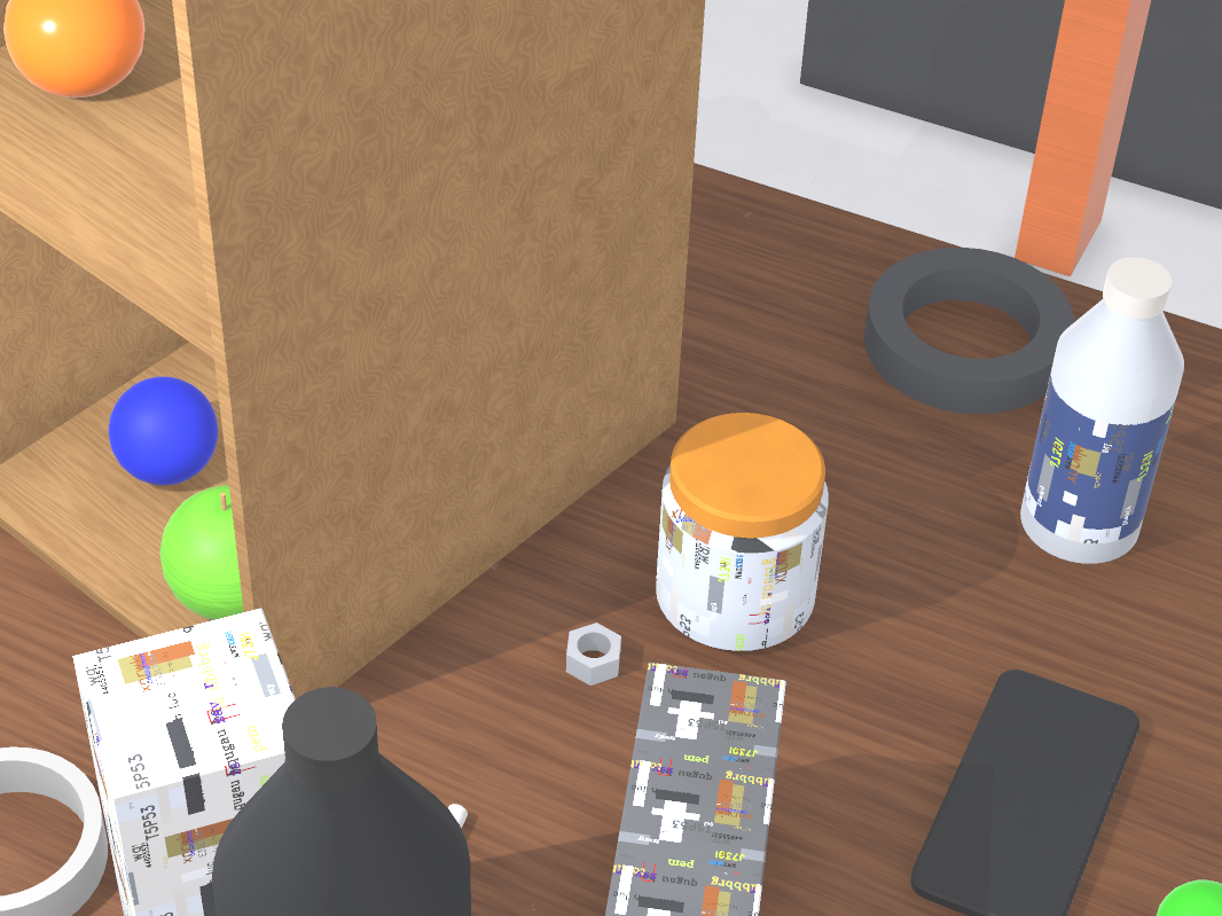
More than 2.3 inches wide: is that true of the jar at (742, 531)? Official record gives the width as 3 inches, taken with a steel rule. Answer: Yes
